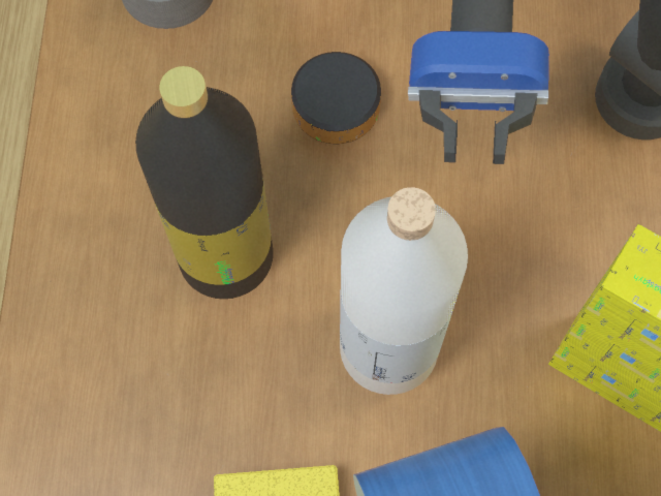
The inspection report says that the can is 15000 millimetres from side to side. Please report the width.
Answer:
I think there's been a mix-up: it looks like 83 millimetres, not 15000 millimetres.
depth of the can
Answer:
1041 millimetres
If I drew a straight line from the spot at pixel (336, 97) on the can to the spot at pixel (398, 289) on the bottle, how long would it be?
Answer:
344 millimetres
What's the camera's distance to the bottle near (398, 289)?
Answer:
743 millimetres
